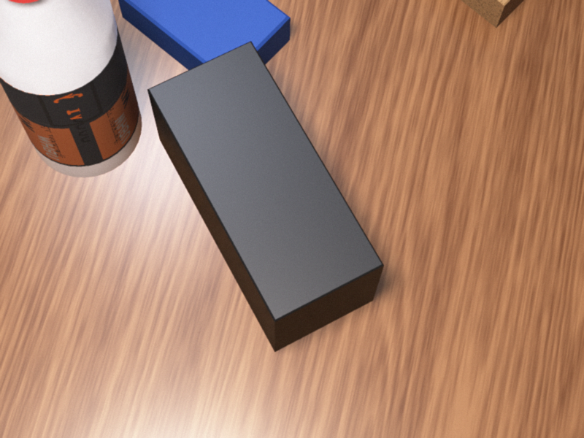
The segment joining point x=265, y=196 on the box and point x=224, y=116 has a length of 4 cm.
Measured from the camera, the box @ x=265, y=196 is 50 cm away.
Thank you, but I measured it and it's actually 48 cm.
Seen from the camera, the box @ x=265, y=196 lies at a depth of 48 cm.
